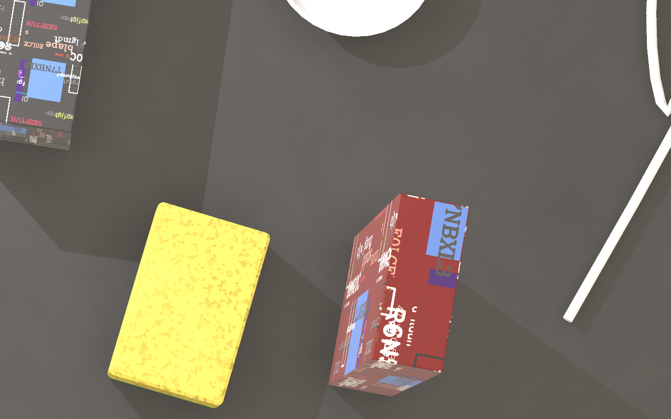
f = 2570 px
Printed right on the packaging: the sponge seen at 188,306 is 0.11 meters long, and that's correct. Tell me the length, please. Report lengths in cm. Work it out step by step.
Physical size ≈ 11.0 cm (given)
Answer: 11.0 cm
